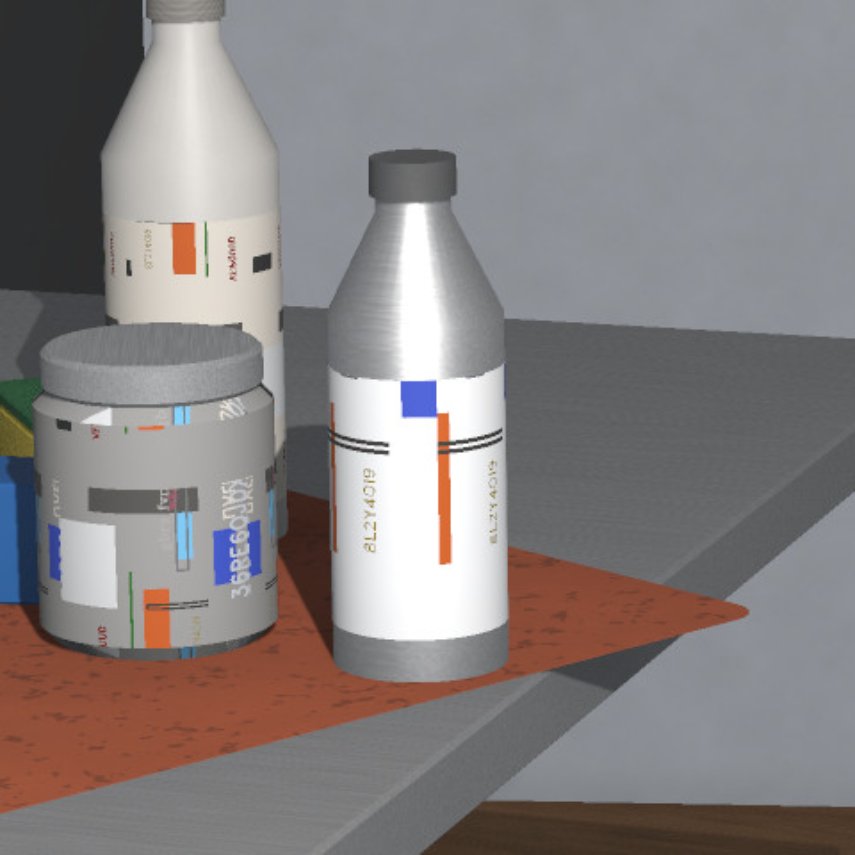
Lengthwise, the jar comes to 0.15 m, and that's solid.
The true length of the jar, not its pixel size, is 0.15 m.
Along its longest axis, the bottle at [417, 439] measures 0.22 m.
